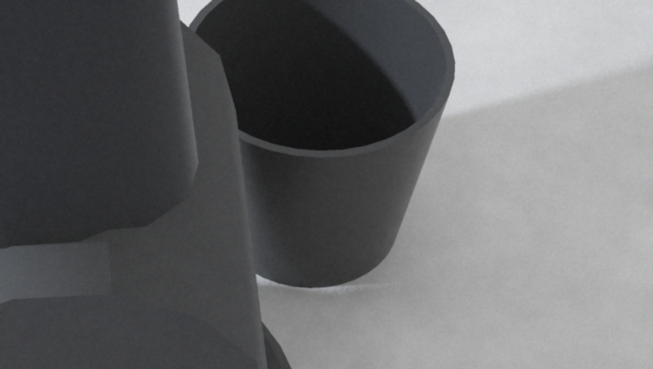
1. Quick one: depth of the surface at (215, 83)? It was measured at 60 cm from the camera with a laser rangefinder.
60 cm, as you mentioned.
